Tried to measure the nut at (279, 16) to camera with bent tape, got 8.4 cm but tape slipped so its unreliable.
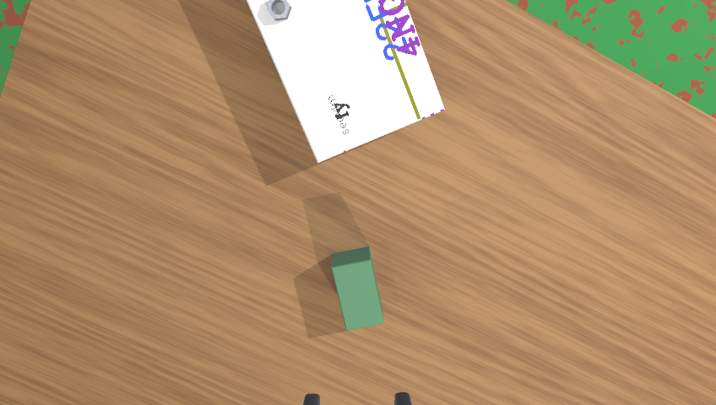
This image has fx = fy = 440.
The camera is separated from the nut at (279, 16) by 20.3 cm.
